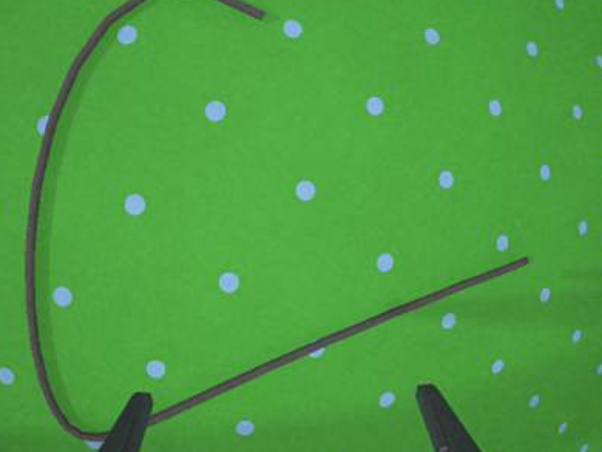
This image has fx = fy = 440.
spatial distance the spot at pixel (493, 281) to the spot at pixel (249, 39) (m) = 0.17
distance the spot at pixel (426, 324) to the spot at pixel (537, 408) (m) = 0.12
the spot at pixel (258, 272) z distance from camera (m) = 0.18
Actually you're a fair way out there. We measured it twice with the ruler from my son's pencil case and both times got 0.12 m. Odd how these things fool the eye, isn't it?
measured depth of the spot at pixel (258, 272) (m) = 0.12
